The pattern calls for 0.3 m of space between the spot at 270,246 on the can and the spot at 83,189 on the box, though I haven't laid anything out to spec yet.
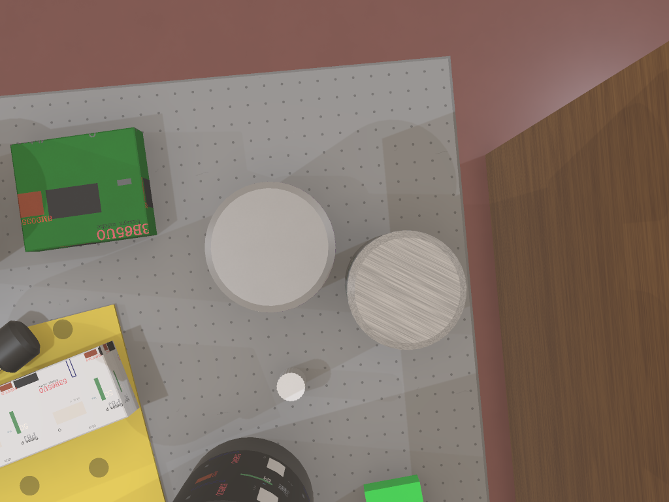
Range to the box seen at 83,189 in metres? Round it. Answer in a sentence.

The box seen at 83,189 sits about 0.59 m away.

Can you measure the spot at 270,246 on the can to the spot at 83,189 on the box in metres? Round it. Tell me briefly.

~0.16 m

